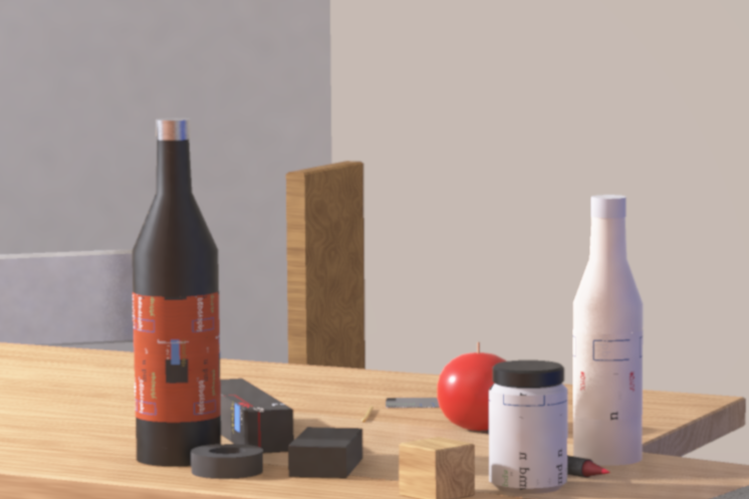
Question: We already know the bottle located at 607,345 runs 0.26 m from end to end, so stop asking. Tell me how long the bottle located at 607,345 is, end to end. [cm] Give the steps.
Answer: Actual size = 26.0 cm, as given
No estimate is needed, so the answer is 26.0 cm.
